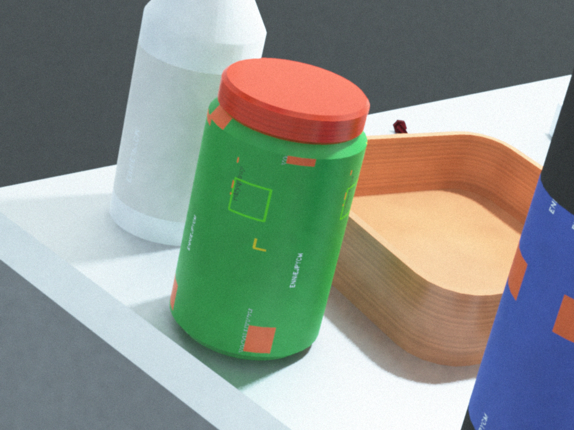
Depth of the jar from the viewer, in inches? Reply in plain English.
25.1 inches from the camera.
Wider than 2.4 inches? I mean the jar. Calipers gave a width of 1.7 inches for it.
No.
